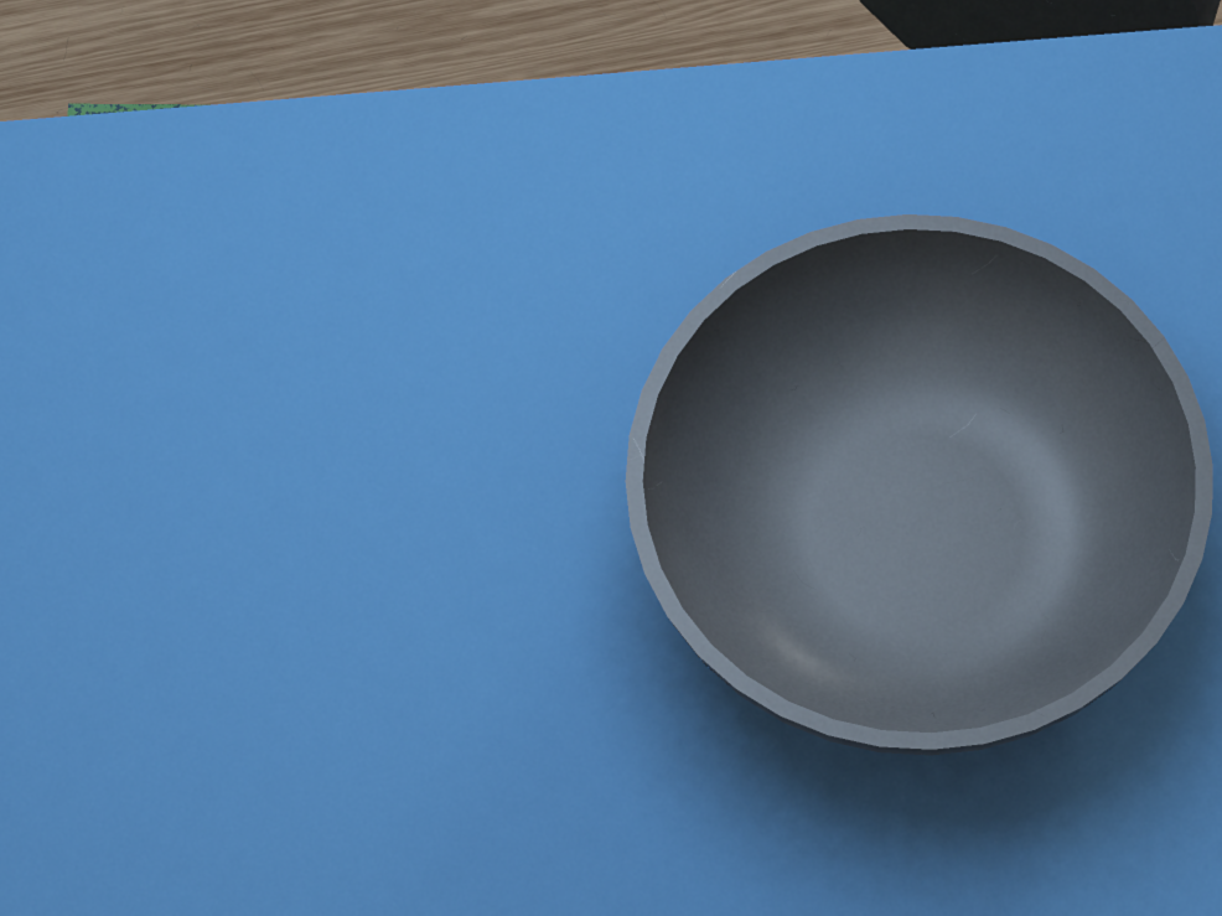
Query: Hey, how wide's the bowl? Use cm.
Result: Close to 10.1 cm.
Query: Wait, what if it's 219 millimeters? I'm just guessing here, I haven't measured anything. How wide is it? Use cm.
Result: Around 10.1 cm across.
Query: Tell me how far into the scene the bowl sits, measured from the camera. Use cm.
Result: Approximately 77.9 cm.
